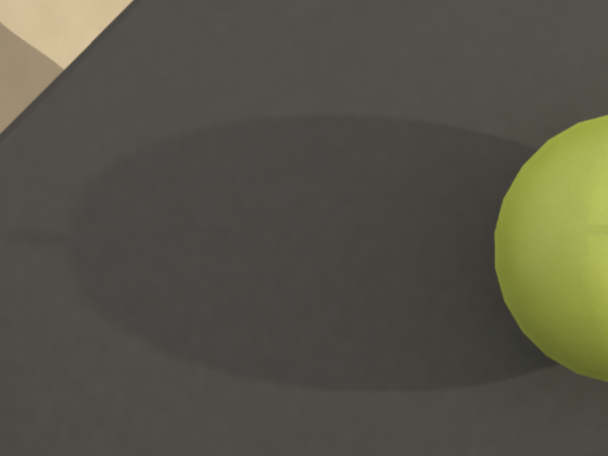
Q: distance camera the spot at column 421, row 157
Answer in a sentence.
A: It's about 0.975 metres away.
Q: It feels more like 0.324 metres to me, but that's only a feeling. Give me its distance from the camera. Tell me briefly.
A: Looks like 0.975 metres.
